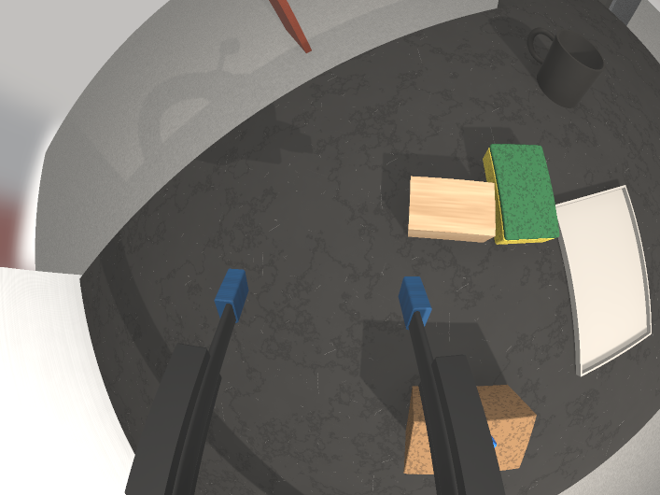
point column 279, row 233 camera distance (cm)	33.5
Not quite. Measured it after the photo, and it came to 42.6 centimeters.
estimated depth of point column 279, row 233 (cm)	42.6
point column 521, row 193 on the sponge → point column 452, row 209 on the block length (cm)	10.6
